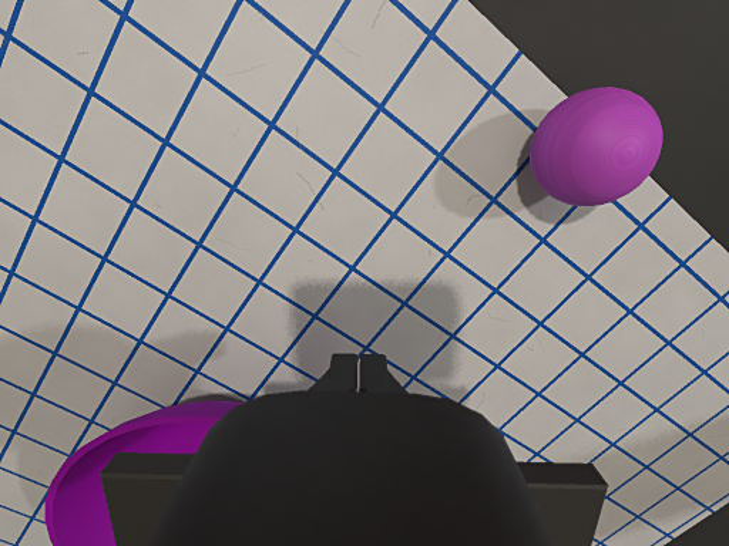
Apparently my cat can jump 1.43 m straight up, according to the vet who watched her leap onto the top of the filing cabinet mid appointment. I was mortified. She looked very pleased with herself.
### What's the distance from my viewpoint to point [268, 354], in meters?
0.187

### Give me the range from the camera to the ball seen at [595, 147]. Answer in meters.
0.117

